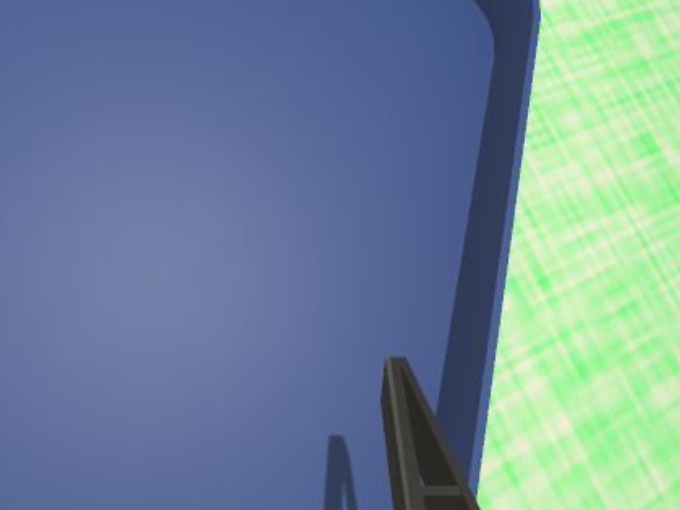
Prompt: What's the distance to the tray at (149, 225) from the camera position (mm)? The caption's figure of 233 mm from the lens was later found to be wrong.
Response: 177 mm, roughly.

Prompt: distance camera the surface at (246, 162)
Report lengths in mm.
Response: Depth: 192 mm.

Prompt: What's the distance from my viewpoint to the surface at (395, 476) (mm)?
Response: It's 107 mm away.

